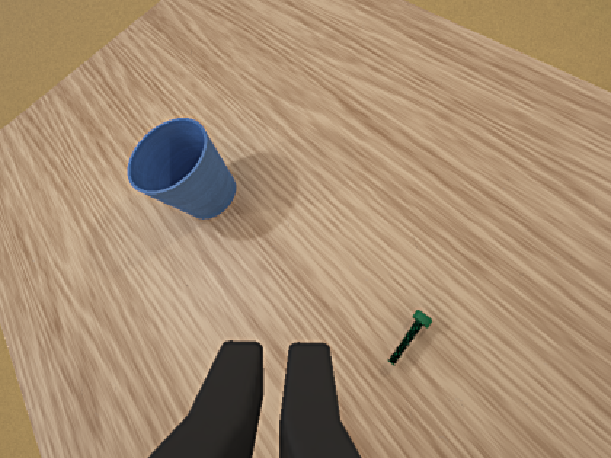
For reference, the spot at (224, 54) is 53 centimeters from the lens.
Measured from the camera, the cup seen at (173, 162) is 42.7 centimeters away.
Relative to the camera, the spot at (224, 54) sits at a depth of 53 centimeters.
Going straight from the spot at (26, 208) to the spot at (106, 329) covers 21.7 centimeters.
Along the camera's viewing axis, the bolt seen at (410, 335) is 30.8 centimeters out.
